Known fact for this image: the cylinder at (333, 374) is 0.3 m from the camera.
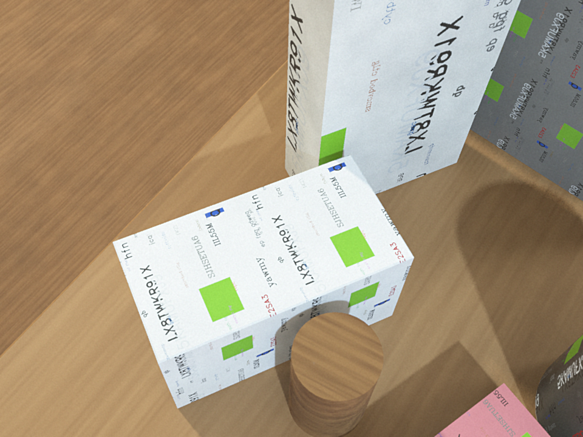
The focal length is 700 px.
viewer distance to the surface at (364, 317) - 0.369 m
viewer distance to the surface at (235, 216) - 0.336 m
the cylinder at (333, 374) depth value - 0.3 m
